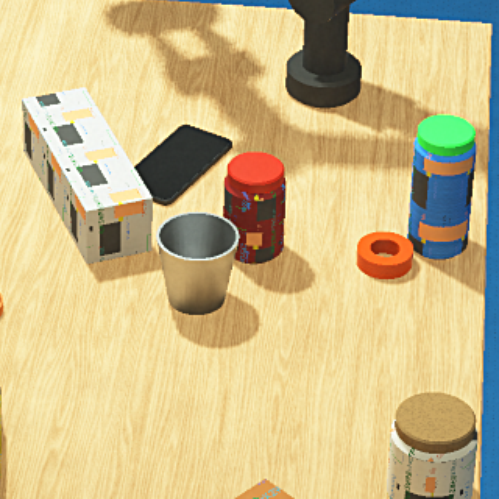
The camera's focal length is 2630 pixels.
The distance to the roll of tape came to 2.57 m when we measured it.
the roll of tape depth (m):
2.57
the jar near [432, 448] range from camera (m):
2.21
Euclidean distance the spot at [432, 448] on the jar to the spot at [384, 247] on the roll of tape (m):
0.39
